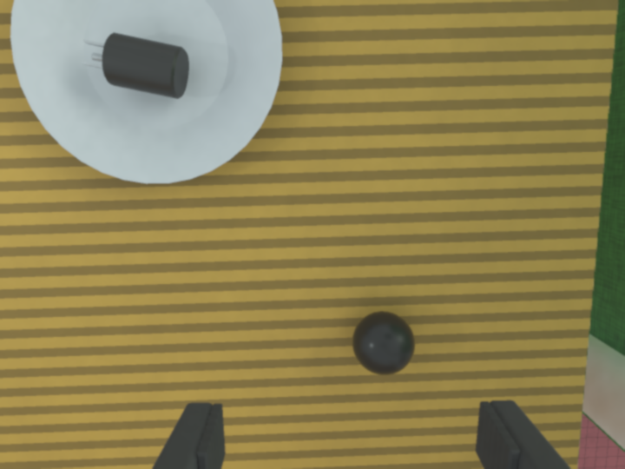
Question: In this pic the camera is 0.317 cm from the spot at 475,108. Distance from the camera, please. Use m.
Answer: About 0.317 m, going by the photo. Is 0.317 cm a typo?

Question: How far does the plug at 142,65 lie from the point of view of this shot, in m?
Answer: Its depth is about 0.269 m.

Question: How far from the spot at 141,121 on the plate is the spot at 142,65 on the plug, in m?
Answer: It comes to 0.049 m.

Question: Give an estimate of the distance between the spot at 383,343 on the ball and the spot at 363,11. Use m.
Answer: About 0.223 m, straight-line.

